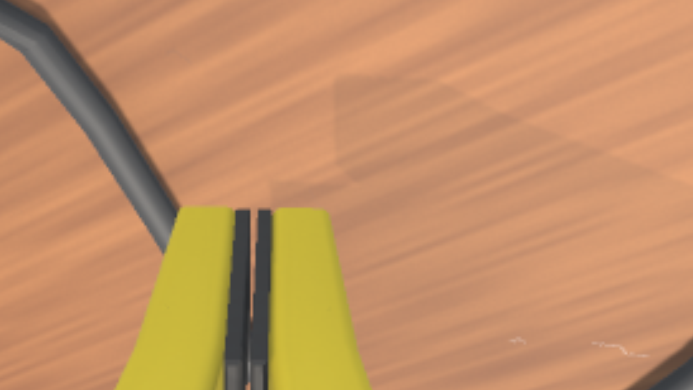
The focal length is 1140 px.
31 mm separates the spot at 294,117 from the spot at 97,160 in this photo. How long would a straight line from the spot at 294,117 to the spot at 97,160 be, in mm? 31
